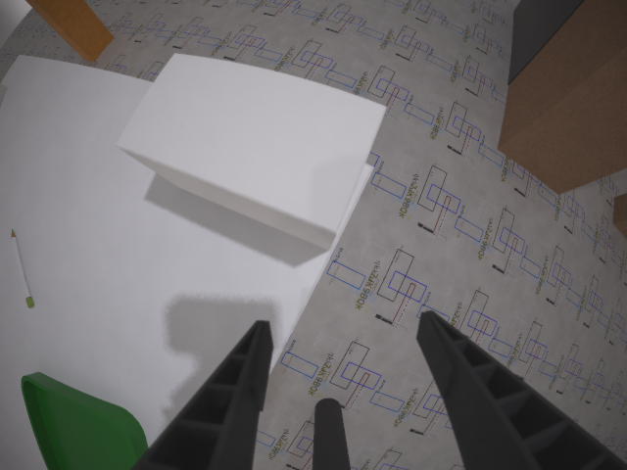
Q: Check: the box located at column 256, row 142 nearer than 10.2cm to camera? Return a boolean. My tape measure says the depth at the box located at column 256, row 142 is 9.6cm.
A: true
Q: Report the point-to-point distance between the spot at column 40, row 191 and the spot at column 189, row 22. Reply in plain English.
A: It comes to 124.1cm.
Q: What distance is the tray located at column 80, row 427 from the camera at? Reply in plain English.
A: That's 14.1cm.
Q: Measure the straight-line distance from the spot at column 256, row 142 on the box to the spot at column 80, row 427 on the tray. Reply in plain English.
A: It comes to 27.5cm.
